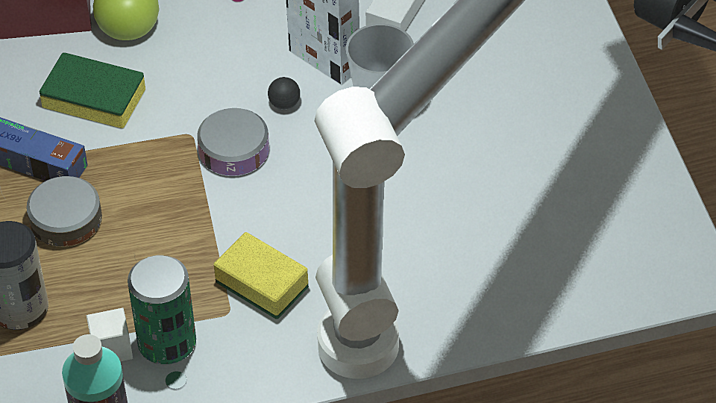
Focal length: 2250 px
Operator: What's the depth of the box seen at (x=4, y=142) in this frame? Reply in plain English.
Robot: Estimated at 2.67 m.
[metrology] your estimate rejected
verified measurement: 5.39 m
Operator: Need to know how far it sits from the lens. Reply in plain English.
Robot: I'll go with the given 5.39 m.
